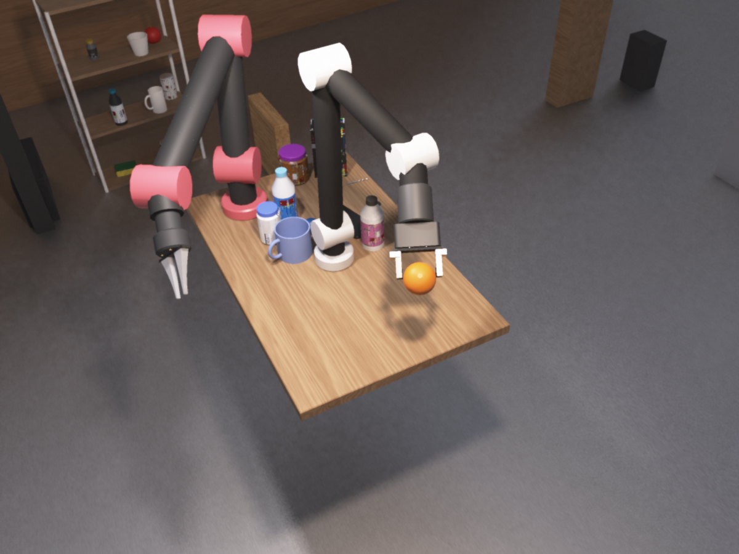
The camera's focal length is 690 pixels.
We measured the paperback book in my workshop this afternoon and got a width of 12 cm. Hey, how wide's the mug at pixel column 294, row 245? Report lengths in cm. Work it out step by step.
Depth ~ 175.6 cm
Endpoints: (275, 235), (312, 245)
Apparent size = sqrt((312 - 275)**2 + (245 - 235)**2) = 38 px
Actual size = depth * apparent size / focal length = 175.6 * 38 / 690 = 9.7 cm
